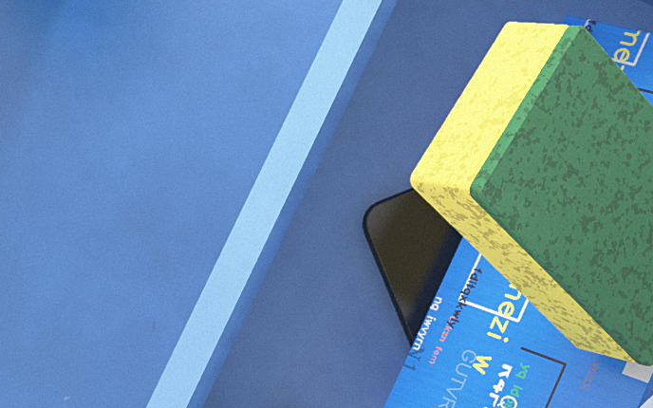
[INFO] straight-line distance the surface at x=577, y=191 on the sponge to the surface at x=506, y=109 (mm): 38
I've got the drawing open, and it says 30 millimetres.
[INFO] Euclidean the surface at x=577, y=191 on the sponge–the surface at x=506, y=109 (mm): 30
